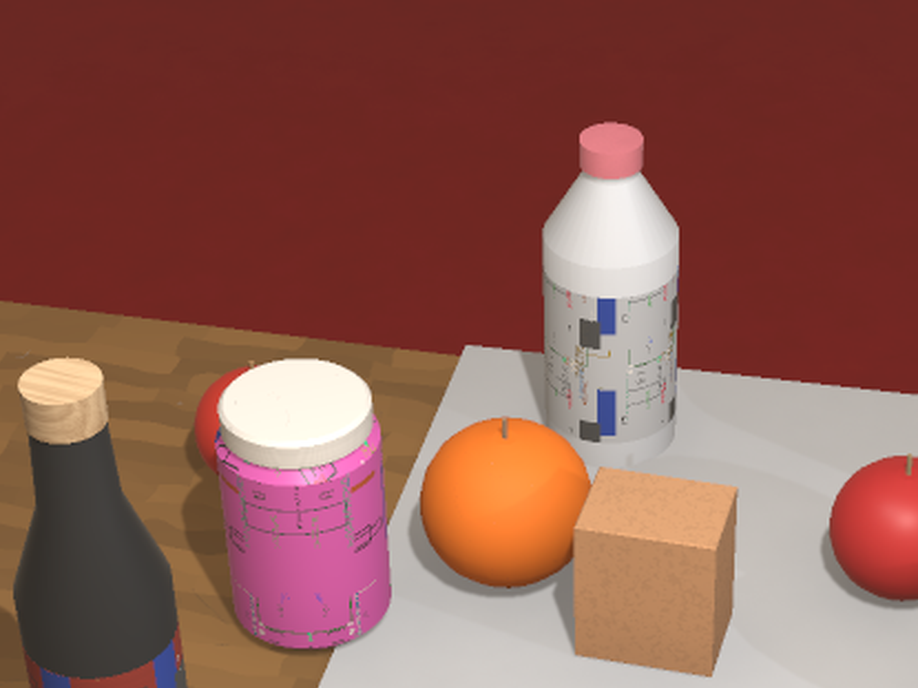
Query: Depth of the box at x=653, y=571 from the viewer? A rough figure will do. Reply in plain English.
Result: I'd estimate 43 in.
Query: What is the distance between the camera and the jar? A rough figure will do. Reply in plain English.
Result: It's 43 in away.
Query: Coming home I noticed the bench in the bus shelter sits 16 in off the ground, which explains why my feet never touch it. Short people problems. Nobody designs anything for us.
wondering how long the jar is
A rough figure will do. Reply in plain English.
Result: around 5 in
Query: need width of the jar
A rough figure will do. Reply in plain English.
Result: I'd estimate 3 in.
